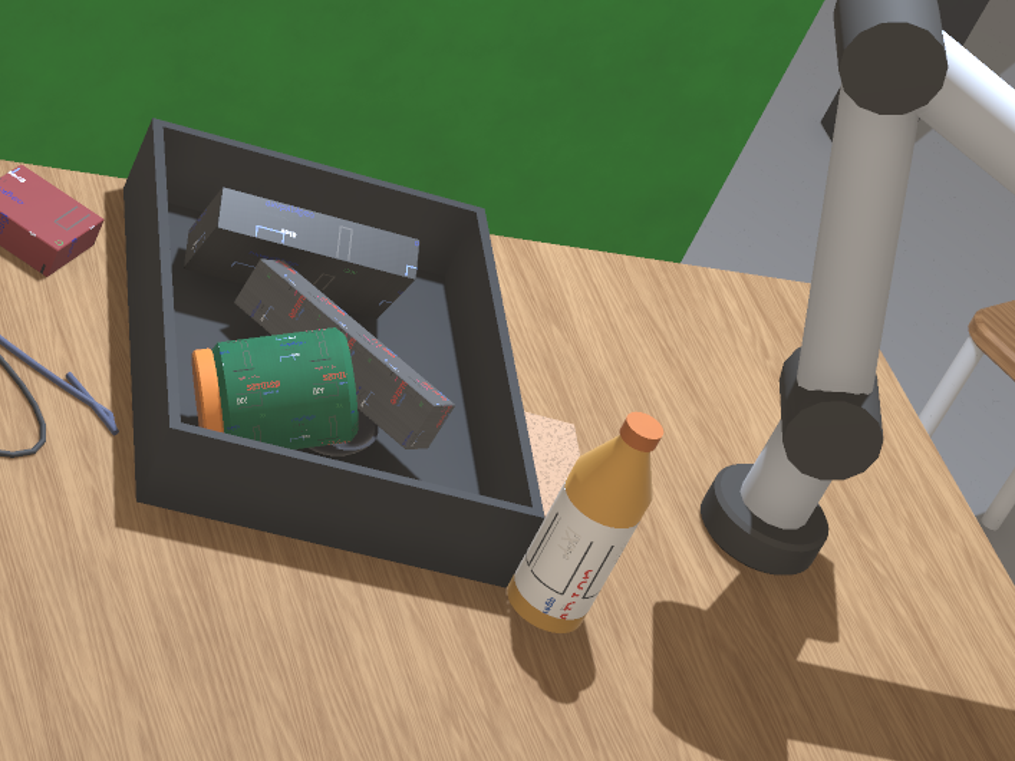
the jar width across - 8 centimeters
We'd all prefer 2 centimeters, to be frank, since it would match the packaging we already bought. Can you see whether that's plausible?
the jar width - 8 centimeters
